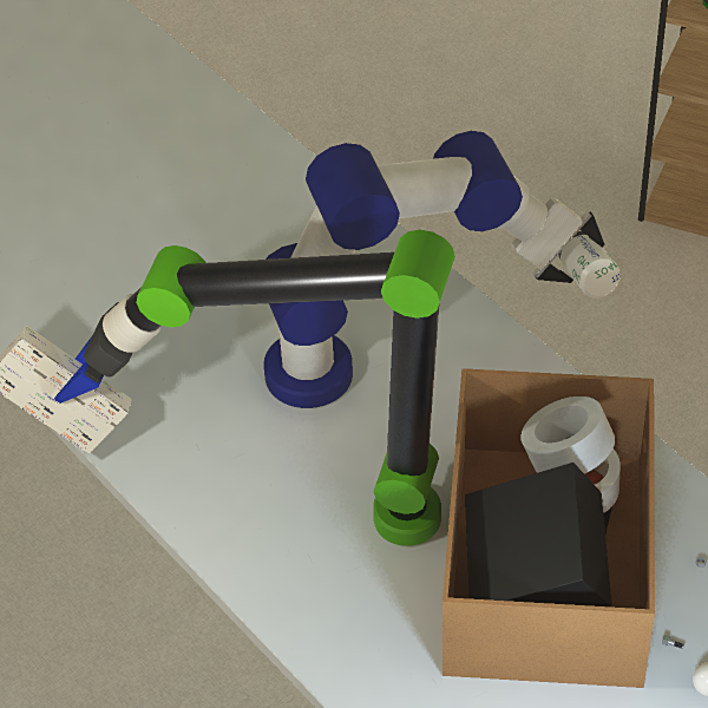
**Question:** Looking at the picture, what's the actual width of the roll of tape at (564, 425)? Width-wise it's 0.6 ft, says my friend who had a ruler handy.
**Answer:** 0.6 ft

